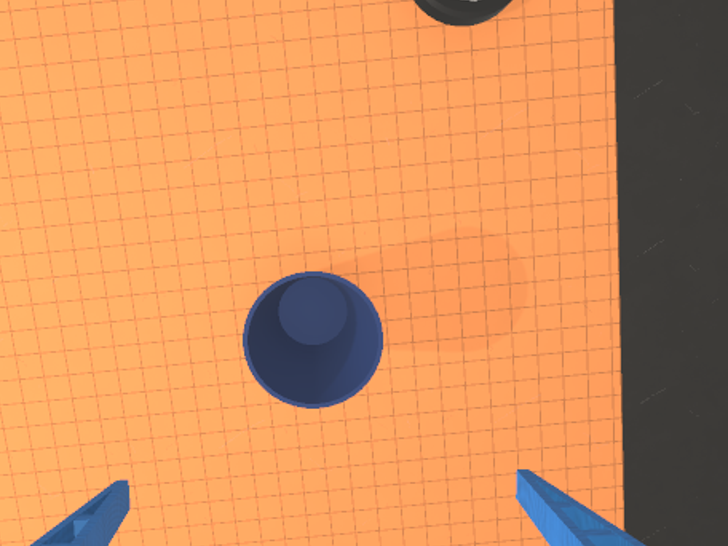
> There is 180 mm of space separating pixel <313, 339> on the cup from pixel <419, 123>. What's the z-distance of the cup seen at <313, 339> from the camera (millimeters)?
approximately 406 millimeters
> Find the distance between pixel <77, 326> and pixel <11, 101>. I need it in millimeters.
approximately 173 millimeters
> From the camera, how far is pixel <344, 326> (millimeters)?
approximately 406 millimeters
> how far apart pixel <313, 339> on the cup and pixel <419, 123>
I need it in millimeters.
180 millimeters
